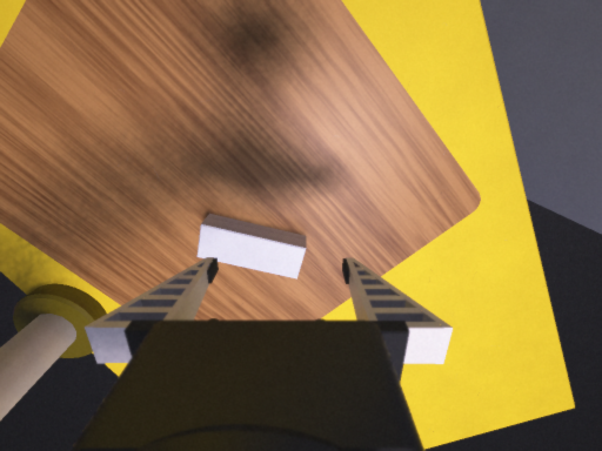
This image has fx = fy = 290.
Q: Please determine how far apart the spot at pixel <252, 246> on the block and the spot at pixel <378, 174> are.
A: 128 mm.
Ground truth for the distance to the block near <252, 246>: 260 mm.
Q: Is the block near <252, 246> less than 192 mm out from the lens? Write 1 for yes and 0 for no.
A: 0
